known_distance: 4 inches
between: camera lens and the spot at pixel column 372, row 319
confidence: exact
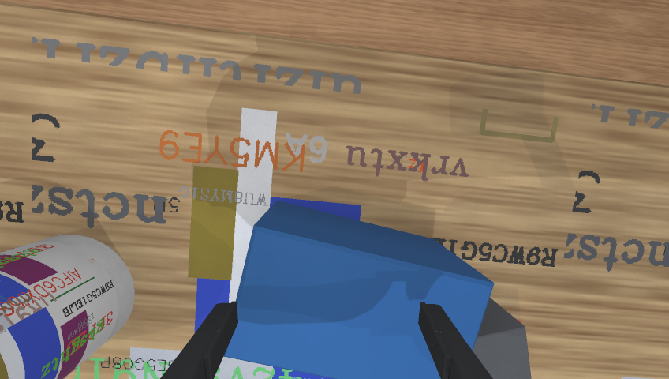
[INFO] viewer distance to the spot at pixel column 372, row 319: 4 inches.
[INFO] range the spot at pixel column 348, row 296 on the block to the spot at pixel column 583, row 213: 6 inches.
